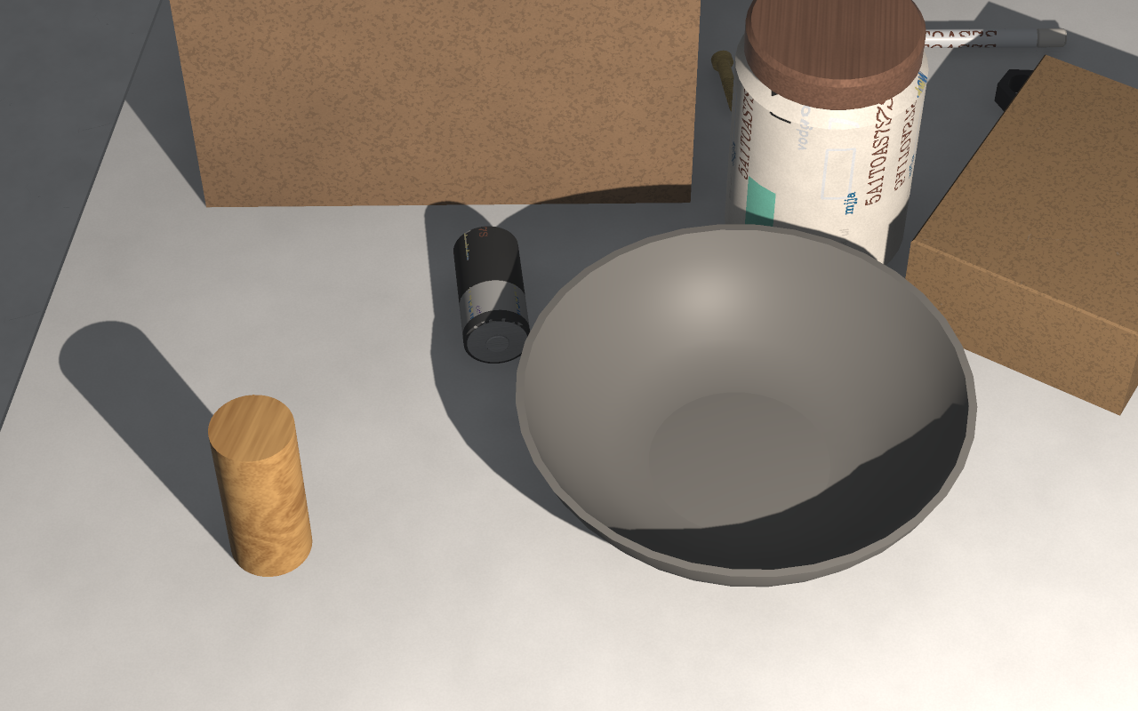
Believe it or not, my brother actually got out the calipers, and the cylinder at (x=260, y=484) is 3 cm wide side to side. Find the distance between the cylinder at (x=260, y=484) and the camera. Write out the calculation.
True span = 3.0 cm (given)
Edge pixels: (220, 493), (302, 478)
Span in the image = sqrt((302 - 220)**2 + (493 - 478)**2) = 83 px
Focal length ~ 2270 px
Distance from the camera = focal length * true span / span in the image = 2270 * 3.0 / 83 = 82.0 cm
